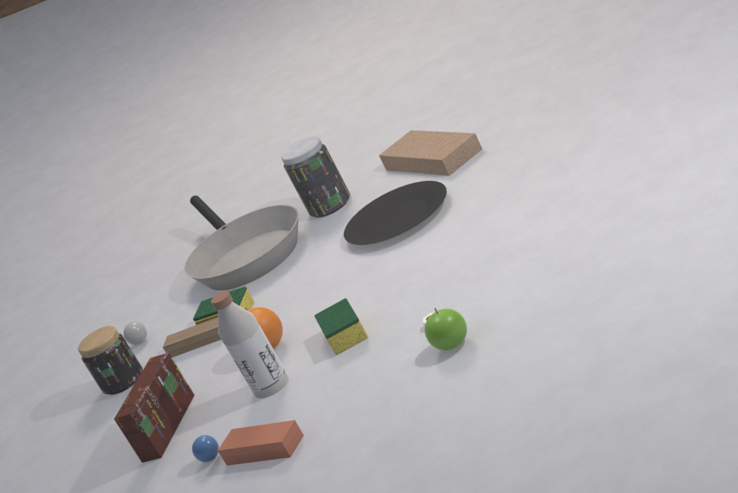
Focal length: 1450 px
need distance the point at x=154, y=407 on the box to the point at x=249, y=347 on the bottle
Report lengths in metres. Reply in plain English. Roughly 0.18m in a straight line.
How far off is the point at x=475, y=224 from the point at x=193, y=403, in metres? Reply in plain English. roughly 0.55m
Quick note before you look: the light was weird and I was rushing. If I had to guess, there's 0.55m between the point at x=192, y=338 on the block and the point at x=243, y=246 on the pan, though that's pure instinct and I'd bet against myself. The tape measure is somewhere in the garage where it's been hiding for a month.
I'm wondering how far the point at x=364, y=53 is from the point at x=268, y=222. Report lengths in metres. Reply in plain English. It's about 0.86m.
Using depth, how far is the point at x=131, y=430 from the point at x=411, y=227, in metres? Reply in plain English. That's roughly 0.61m.
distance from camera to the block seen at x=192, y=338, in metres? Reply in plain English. Roughly 2.49m from the viewpoint.
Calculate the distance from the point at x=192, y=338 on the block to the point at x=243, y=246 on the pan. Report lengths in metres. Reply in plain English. They're about 0.35m apart.
